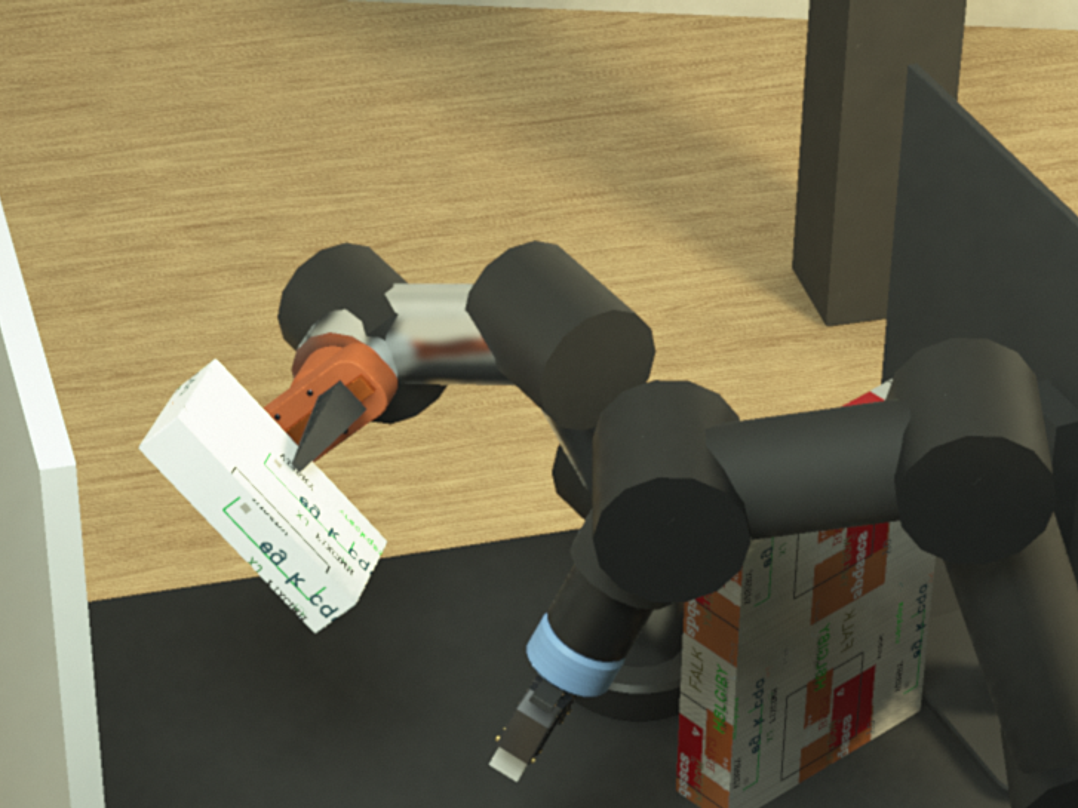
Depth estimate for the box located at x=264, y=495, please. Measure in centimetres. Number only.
244
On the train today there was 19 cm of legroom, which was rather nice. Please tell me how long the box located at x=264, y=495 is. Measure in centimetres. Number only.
18
